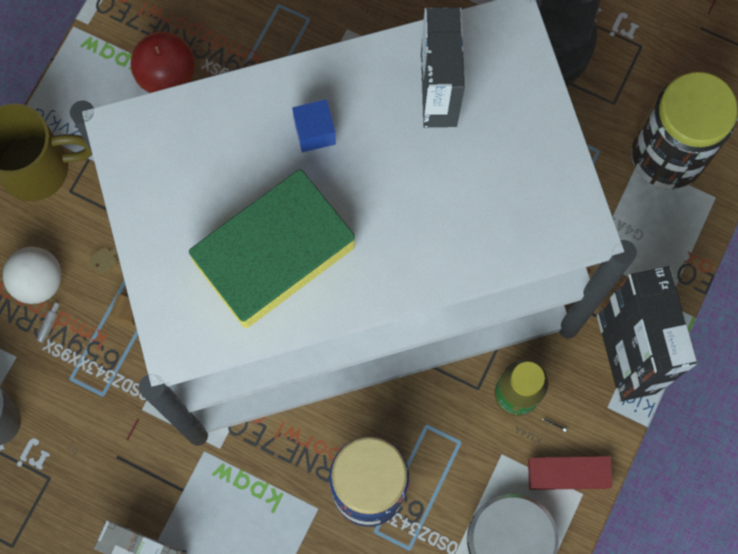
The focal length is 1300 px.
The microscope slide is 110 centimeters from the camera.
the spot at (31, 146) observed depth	135.6 centimeters.
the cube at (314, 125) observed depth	102.7 centimeters.
